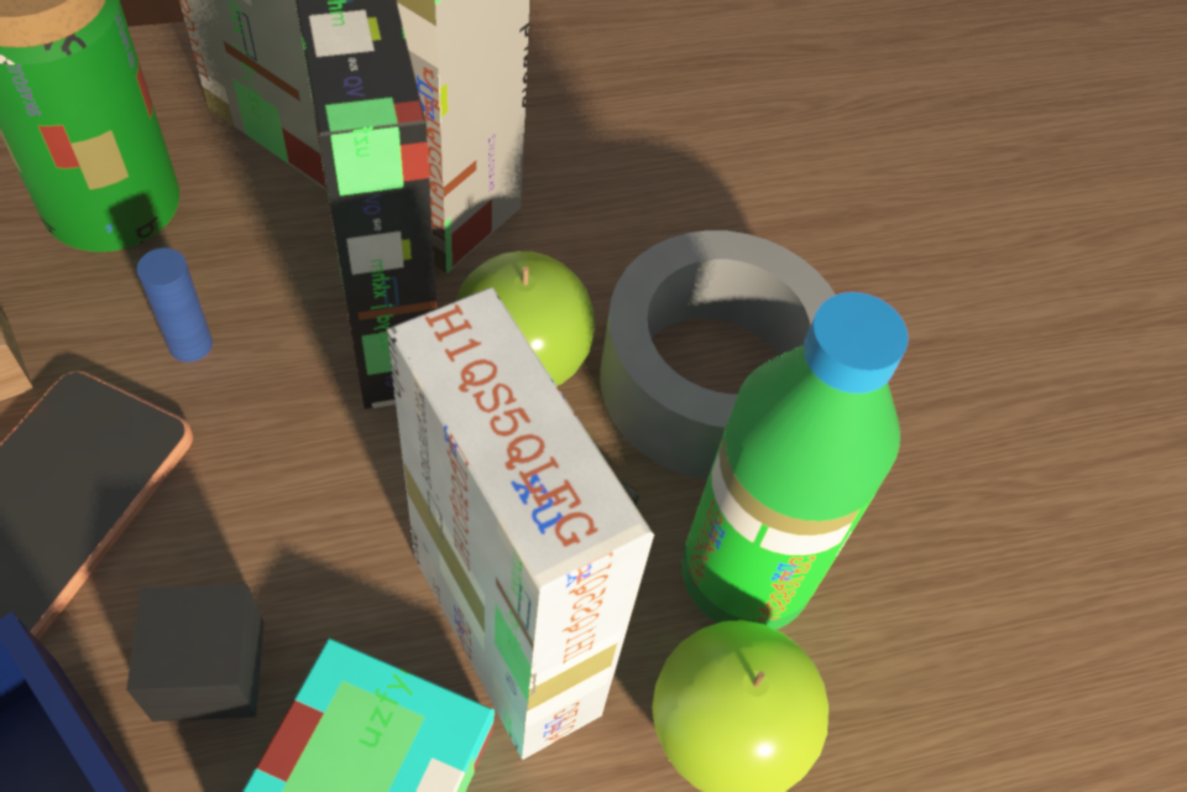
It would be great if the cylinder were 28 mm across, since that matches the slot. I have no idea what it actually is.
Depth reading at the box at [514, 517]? 331 mm
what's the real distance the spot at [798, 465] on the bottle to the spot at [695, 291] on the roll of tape 196 mm
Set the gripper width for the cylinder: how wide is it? 20 mm
